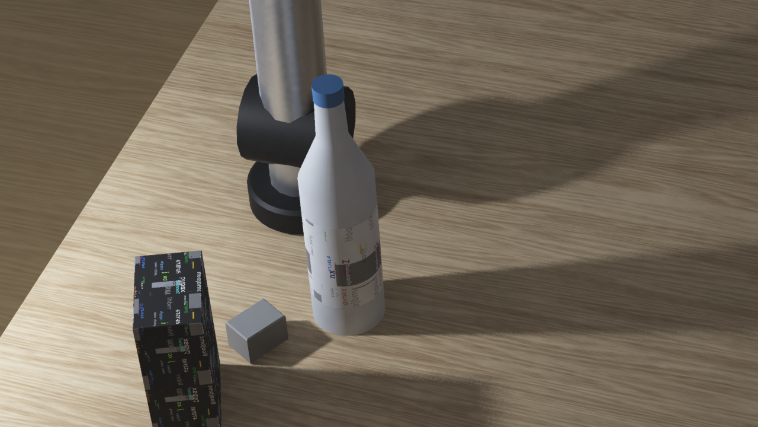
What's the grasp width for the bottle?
0.08 m.
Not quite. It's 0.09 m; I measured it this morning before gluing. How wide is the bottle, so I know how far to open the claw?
0.09 m.
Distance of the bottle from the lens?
2.26 m.
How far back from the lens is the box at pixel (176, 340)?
2.17 m.
